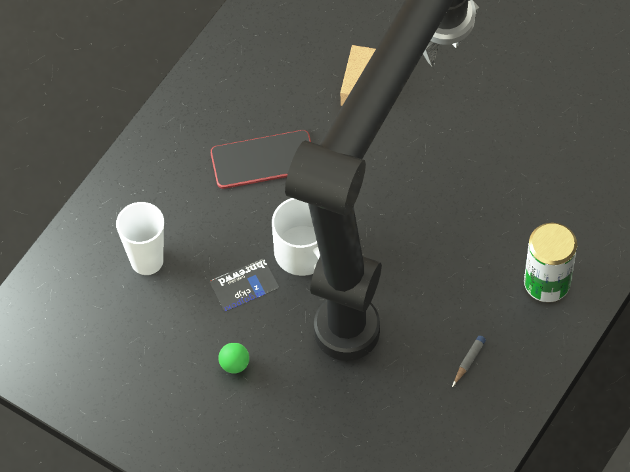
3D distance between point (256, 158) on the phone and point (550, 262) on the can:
0.49 m
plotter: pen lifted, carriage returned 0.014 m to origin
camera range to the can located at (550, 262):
3.1 m
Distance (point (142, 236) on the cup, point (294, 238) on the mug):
0.22 m
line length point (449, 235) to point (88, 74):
1.34 m
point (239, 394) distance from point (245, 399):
0.01 m
